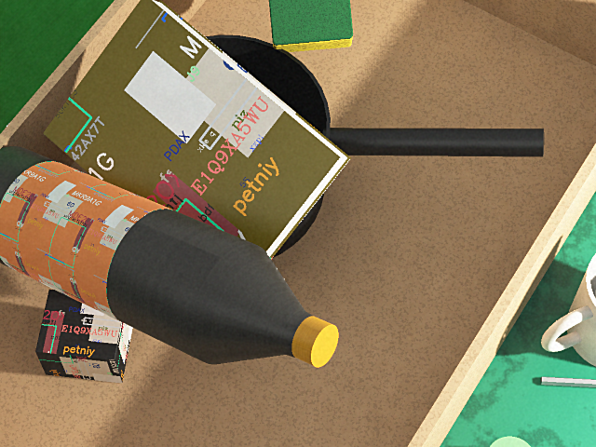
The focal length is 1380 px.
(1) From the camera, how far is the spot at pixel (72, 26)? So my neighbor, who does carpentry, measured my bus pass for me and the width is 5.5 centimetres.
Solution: 185.1 centimetres.
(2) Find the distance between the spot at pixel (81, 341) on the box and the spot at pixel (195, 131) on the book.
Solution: 18.6 centimetres.
